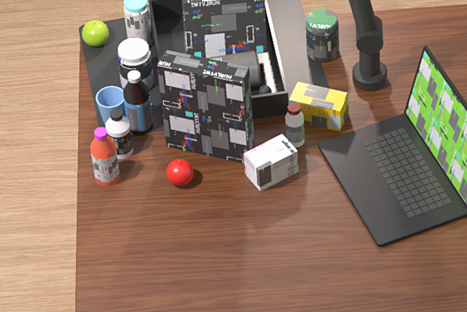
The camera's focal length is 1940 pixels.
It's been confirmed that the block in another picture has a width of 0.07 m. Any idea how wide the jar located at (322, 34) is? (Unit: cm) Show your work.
Depth ≈ 487.0 cm
Edges: (306, 35), (338, 34)
Size in the image = √((338 − 306)² + (35 − 34)²) = 32 px
Actual size = depth × size in the image / focal length = 487.0 × 32 / 1940 = 8.0 cm
